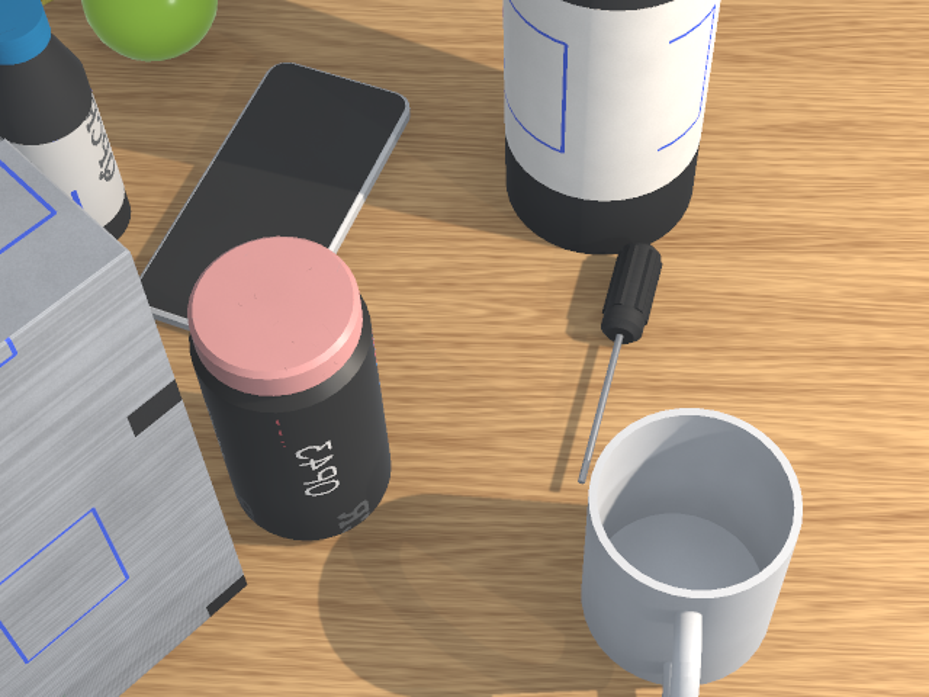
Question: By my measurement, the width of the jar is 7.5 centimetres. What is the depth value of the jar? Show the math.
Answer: True span = 7.5 cm, as given
Edge pixels: (210, 414), (376, 361)
Apparent span = sqrt((376 - 210)**2 + (414 - 361)**2) = 174 px
Focal length ~ 1590 px
Distance = focal length * true span / apparent span = 1590 * 7.5 / 174 = 68.5 cm
